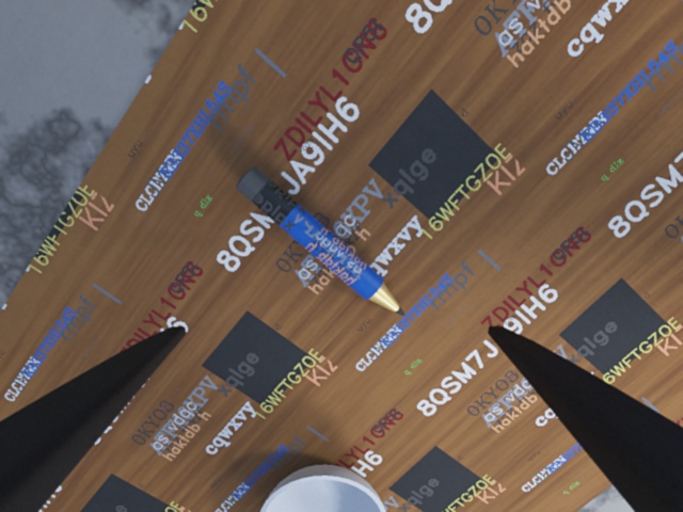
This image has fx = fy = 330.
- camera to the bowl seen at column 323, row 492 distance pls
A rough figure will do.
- 9 in
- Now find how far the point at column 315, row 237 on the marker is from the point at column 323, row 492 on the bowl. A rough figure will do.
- 7 in
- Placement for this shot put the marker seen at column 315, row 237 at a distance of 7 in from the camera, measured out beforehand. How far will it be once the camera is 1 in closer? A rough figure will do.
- 6 in
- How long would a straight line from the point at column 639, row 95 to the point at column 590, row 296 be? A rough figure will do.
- 5 in
